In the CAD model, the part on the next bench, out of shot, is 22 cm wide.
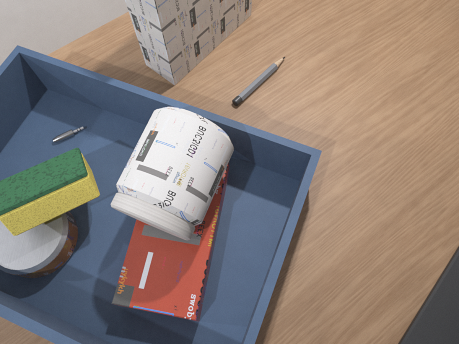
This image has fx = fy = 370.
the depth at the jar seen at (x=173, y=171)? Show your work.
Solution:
Actual size: about 8.3 cm
Opposite edges: (133, 151), (216, 188)
Size in pixels = sqrt((216 - 133)^2 + (188 - 151)^2) = 91 px
Distance = focal length * actual size / size in pixels = 370 * 8.3 / 91 = 33.7 cm
